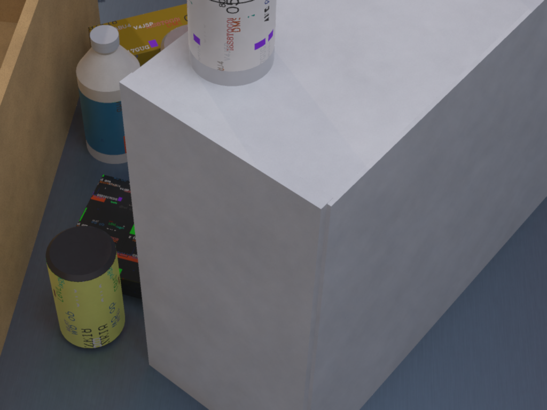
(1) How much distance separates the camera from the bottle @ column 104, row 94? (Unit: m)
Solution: roughly 1.227 m
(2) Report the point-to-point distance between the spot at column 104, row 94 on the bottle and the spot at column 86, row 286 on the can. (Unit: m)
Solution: roughly 0.251 m
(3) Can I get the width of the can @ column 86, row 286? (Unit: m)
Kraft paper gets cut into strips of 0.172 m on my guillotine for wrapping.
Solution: roughly 0.064 m
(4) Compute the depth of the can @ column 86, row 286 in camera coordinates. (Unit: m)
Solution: roughly 1.068 m
